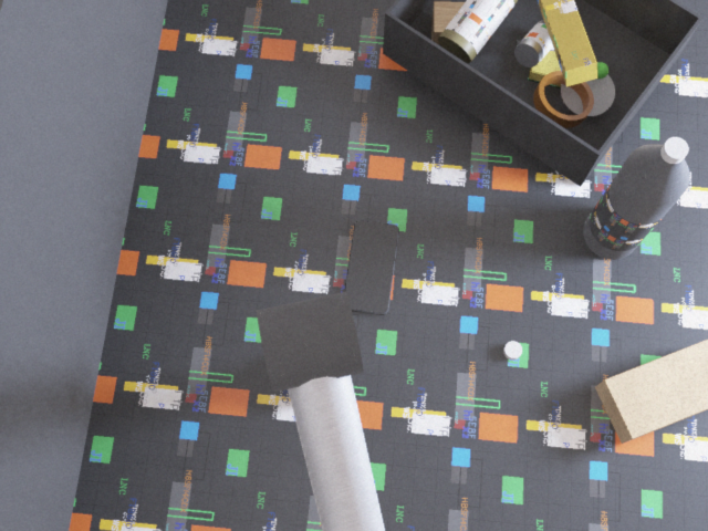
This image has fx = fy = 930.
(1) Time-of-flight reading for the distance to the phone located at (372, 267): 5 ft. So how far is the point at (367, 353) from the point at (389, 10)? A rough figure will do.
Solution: about 2 ft
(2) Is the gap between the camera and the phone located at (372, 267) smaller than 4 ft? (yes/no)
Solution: no
